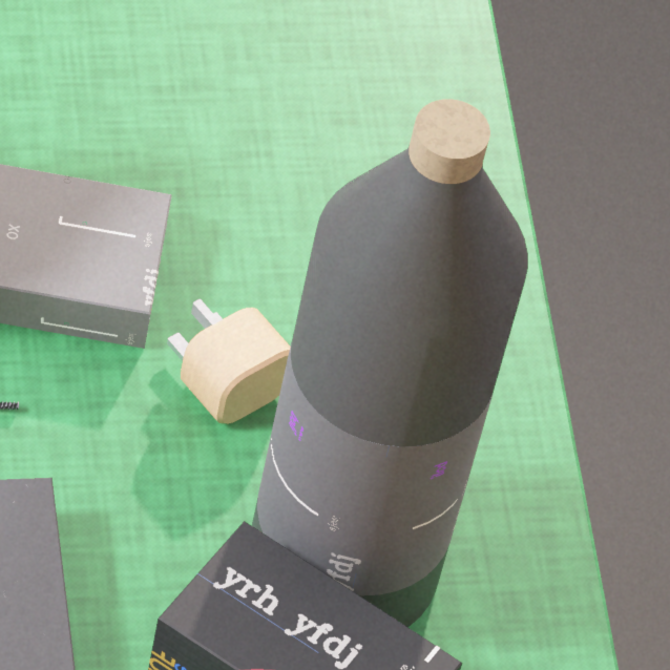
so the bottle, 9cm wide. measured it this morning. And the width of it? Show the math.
Physical size = 9.0 cm (your figure)
Answer: 9.0 cm
